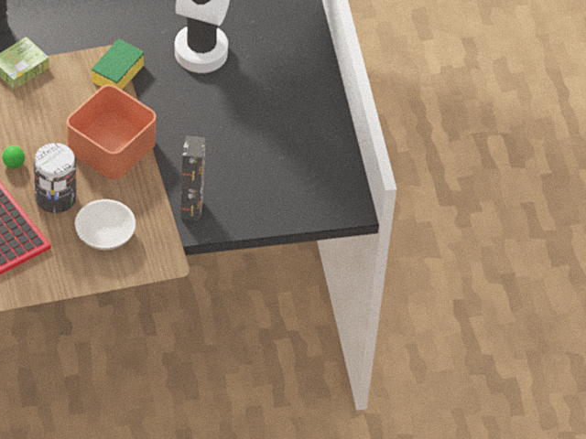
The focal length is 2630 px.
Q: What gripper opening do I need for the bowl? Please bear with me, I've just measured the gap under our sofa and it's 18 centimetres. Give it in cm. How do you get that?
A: Distance from the camera ≈ 476.3 cm
Edges: (75, 224), (135, 224)
Size in the image = 135 - 75 = 60 px
Physical size = distance from the camera * size in the image / focal length = 476.3 * 60 / 2630 = 10.9 cm
